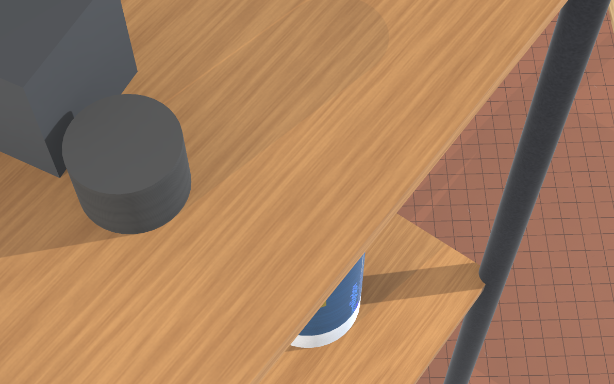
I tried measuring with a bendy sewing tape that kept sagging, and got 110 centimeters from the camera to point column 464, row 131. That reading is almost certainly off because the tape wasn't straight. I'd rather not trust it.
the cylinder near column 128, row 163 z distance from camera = 25 centimeters
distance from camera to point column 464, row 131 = 112 centimeters
